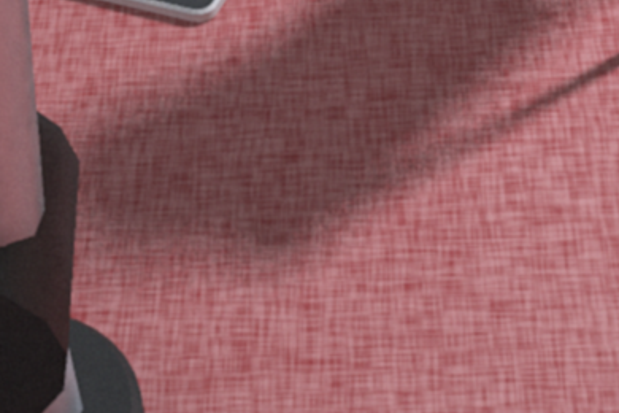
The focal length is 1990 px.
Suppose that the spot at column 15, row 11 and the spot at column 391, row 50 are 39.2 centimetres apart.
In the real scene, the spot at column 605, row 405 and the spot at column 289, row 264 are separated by 15.8 centimetres, point to point.
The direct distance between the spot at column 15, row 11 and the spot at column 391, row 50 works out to 39.2 centimetres.
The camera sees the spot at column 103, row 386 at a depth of 83.1 centimetres.
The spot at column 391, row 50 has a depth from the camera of 101.2 centimetres.
